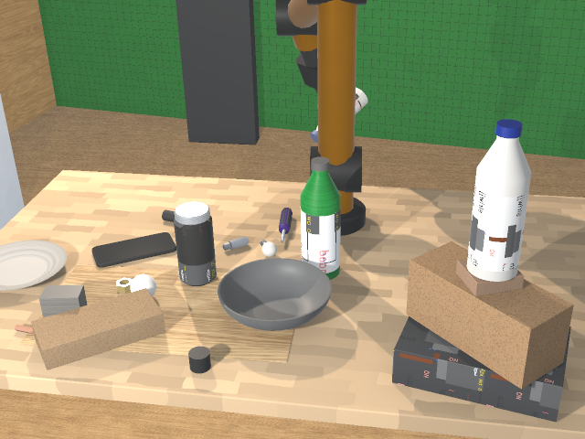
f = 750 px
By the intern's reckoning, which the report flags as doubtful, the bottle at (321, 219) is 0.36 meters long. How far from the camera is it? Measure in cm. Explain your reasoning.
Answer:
Real size ≈ 19.4 cm
Edges: (320, 156), (320, 269)
Apparent size = 269 − 156 = 113 px
Distance from the camera = focal length × real size / apparent size = 750 × 19.4 / 113 = 128.8 cm
